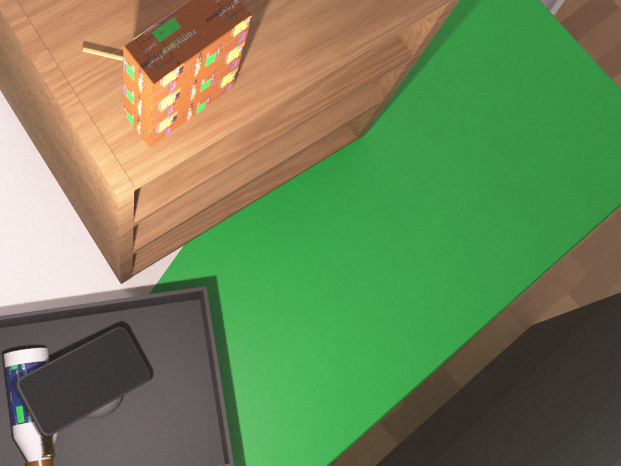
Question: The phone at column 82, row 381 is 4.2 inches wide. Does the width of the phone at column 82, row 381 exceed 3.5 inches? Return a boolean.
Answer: True

